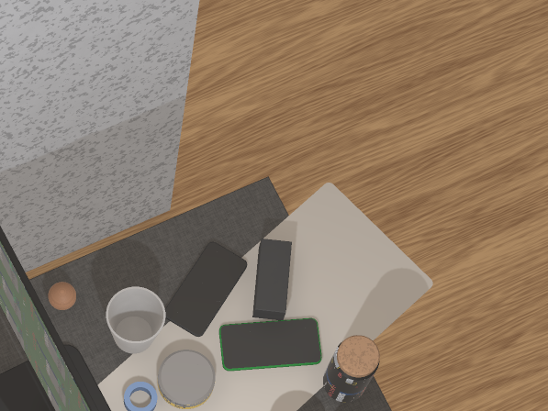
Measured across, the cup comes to 0.3 feet.
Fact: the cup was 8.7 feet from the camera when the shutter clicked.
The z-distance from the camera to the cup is 8.7 feet.
